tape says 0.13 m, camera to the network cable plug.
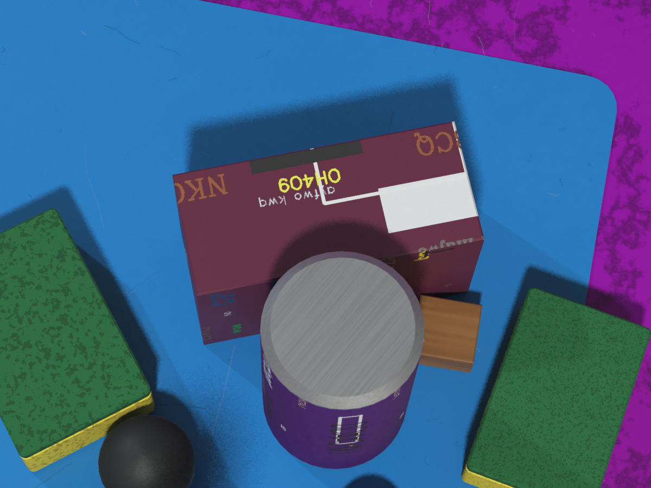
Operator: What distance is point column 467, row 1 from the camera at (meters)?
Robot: approx. 0.93 m
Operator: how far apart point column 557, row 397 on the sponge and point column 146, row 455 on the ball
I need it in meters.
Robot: approx. 0.18 m
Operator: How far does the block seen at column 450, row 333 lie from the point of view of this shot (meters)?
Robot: approx. 0.85 m
